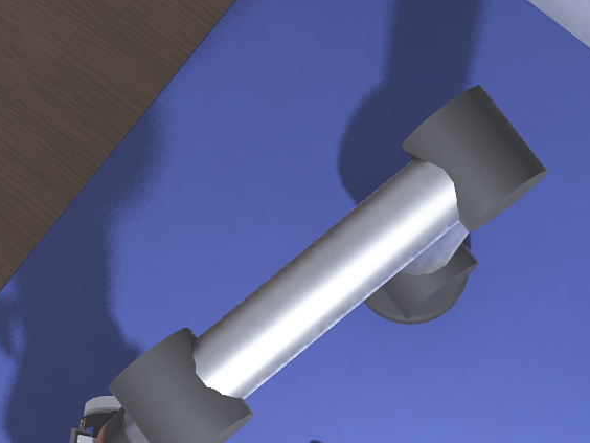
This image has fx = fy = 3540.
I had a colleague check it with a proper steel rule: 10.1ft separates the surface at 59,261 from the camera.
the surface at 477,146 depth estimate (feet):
8.9
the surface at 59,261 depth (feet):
10.1
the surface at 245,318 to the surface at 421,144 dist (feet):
0.6
